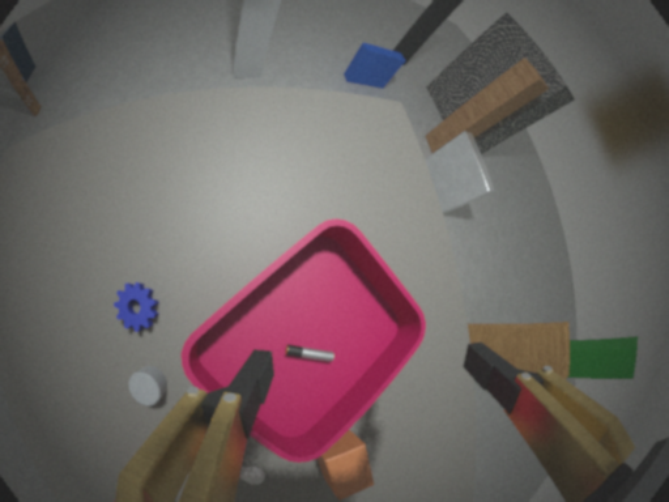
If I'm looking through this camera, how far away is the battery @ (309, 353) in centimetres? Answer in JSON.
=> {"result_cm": 20.8}
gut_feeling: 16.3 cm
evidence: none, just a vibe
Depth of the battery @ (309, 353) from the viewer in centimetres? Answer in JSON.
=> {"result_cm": 20.8}
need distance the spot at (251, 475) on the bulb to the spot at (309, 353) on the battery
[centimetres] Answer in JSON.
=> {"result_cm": 13.8}
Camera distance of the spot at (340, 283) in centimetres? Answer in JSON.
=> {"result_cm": 24.3}
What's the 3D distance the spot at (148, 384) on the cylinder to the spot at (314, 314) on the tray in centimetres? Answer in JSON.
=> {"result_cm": 16.3}
